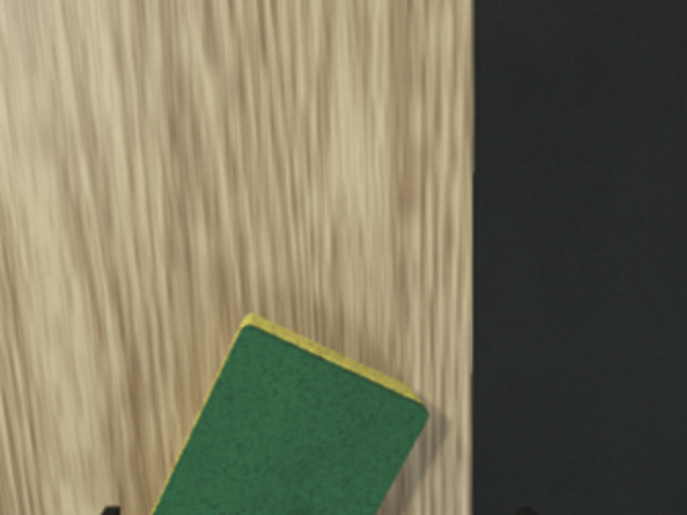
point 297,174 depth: 19.8 centimetres
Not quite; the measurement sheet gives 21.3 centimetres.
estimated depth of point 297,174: 21.3 centimetres
